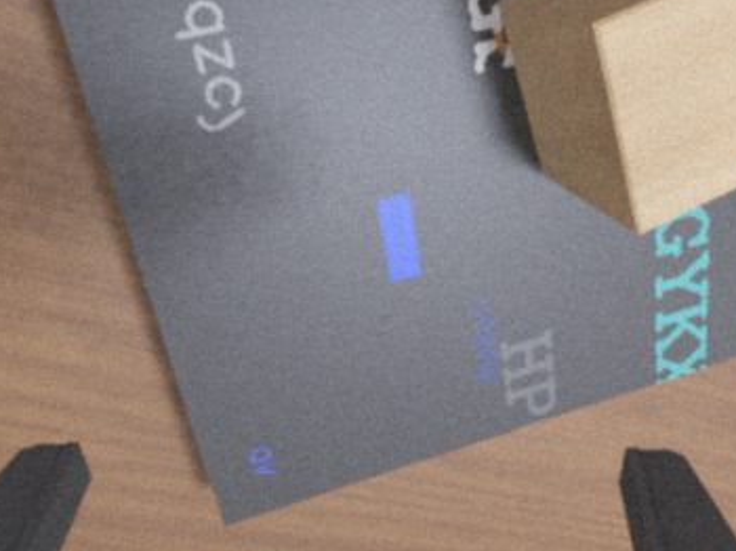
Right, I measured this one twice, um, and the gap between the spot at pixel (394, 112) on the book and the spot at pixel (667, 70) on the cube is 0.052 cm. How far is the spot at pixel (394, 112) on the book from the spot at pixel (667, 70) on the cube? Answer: It looks closer to 0.052 m, so I'd double-check that 0.052 cm.
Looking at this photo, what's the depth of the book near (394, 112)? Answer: 0.159 m
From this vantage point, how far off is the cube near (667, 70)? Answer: 0.128 m
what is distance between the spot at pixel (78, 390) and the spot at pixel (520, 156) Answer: 0.105 m
